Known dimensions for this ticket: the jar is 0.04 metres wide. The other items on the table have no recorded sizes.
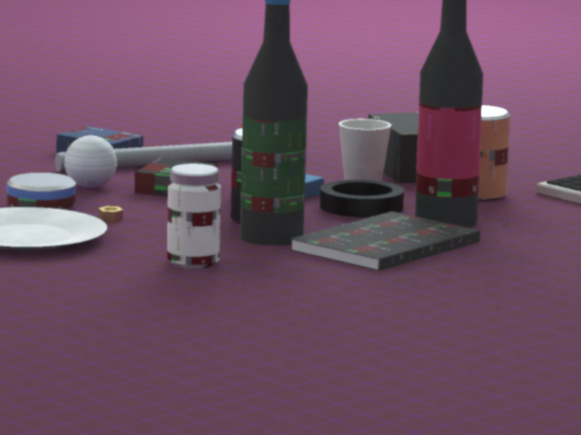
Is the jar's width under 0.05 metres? yes
